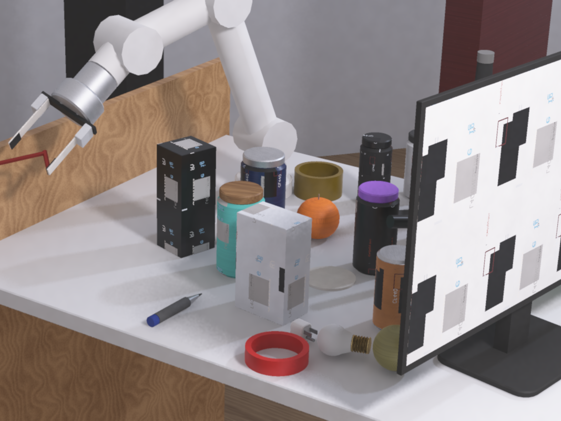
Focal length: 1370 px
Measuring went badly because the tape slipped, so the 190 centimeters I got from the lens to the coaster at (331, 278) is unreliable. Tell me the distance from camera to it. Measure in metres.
2.25
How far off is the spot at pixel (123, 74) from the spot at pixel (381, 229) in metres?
0.51
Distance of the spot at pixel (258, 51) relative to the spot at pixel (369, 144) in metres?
2.7
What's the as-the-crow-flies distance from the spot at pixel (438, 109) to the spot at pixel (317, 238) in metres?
0.75
